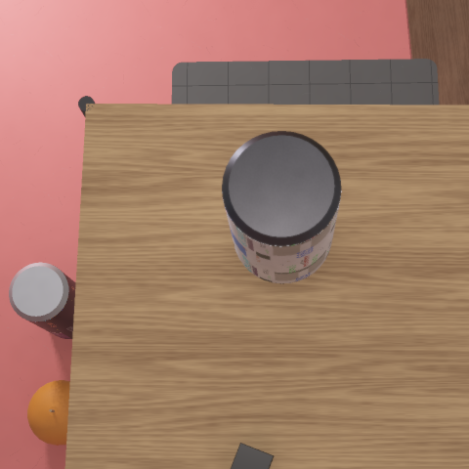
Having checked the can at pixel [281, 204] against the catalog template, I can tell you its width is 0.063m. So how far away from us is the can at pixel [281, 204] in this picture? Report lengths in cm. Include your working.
True size = 6.3 cm, as given
Edges: (228, 220), (340, 192)
Apparent size = sqrt((340 - 228)^2 + (220 - 192)^2) = 115 px
Focal length: about 940 px
Depth = focal length * true size / apparent size = 940 * 6.3 / 115 = 51.5 cm
